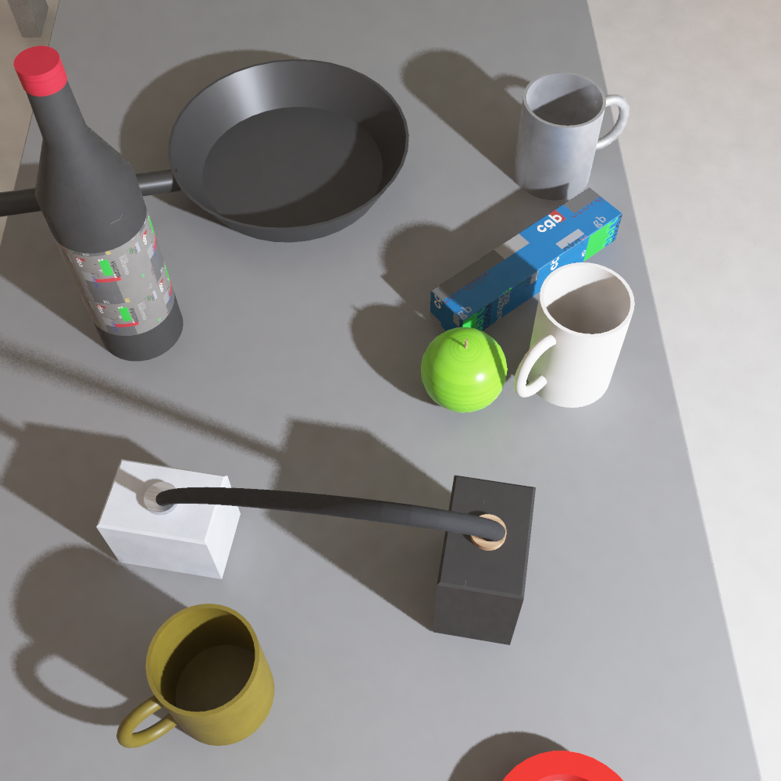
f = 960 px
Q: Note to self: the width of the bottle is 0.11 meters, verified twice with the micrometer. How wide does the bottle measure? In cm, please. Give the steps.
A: Real size ≈ 11.0 cm (as stated)
Answer: 11.0 cm
